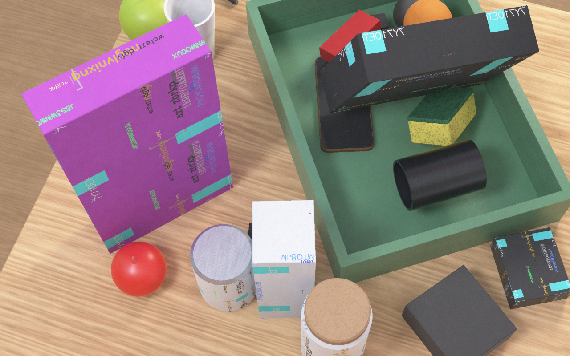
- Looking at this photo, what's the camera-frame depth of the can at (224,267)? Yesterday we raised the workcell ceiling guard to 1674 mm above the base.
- 962 mm
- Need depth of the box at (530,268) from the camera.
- 1043 mm
